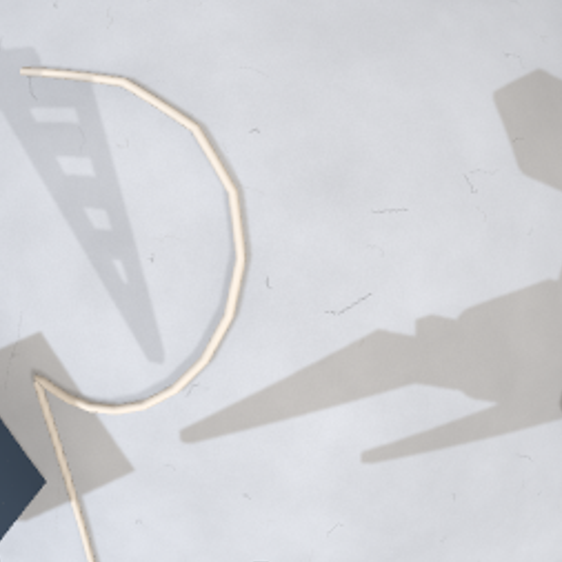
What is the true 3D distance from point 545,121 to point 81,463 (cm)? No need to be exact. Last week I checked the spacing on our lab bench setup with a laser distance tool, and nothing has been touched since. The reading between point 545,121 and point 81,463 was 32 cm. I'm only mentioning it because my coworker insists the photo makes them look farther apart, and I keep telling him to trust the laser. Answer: 32 cm
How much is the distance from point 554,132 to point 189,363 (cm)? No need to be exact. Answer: 24 cm
